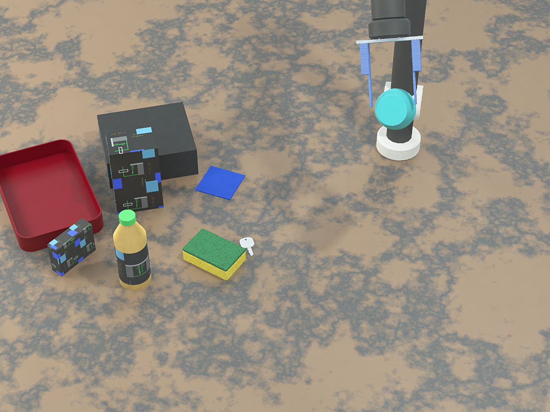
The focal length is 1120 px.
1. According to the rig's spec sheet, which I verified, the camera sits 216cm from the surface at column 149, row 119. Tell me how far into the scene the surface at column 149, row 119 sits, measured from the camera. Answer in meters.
2.16 meters.
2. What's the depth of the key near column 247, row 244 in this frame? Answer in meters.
2 meters.
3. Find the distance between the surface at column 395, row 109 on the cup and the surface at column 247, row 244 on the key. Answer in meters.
0.43 meters.
